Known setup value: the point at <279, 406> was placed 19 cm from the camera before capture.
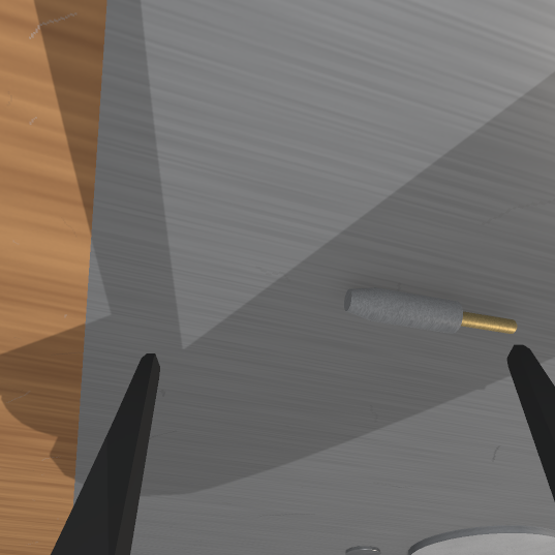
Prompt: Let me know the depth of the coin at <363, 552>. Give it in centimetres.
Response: It's 32.4 cm away.

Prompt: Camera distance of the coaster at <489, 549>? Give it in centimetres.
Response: It's 31.1 cm away.

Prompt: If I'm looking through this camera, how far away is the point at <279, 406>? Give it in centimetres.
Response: That's 19 cm.

